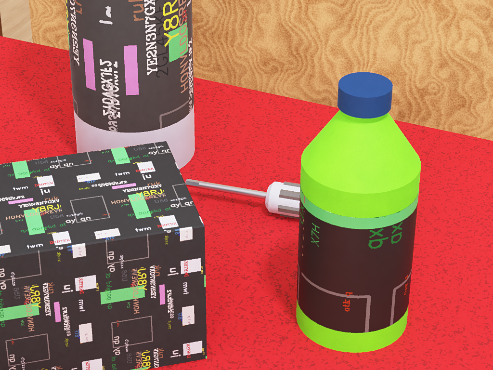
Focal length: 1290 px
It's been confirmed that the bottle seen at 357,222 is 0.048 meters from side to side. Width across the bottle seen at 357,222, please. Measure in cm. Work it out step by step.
Physical size ≈ 4.8 cm (your figure)
There's nothing to calculate: the width is 4.8 cm.
